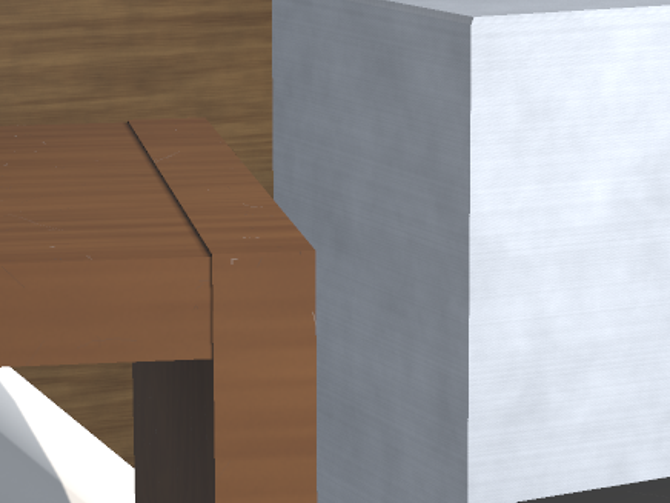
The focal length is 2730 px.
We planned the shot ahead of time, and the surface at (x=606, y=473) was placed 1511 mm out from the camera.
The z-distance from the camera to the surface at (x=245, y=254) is 403 mm.
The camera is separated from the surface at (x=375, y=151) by 1538 mm.
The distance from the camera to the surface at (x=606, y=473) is 1511 mm.
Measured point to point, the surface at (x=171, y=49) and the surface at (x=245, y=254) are 2928 mm apart.
